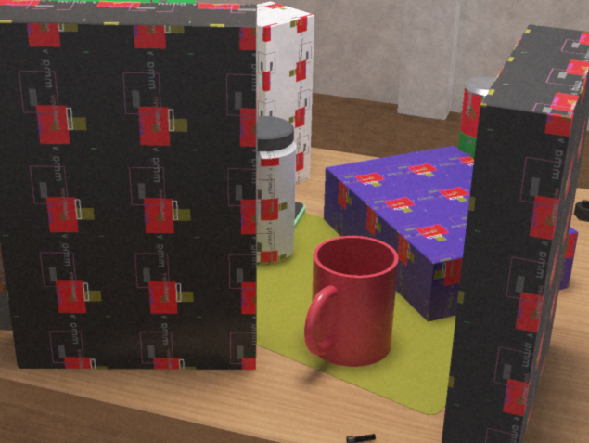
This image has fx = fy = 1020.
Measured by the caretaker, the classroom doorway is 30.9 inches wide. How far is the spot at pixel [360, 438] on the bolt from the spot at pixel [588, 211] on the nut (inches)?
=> 18.3
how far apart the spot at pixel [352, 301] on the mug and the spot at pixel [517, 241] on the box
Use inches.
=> 8
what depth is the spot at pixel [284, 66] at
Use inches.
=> 43.2
